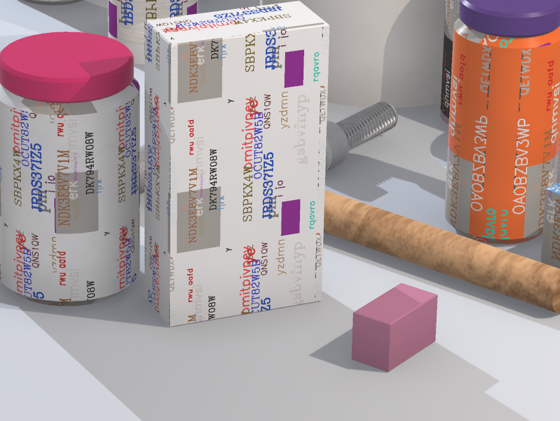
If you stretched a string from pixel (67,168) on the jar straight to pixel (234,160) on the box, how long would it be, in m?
Roughly 0.09m.
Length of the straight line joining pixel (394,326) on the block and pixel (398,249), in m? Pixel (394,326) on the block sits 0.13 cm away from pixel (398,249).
0.13 cm can't be right. It looks like about 0.13m.
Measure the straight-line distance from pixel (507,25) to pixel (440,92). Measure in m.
Roughly 0.27m.
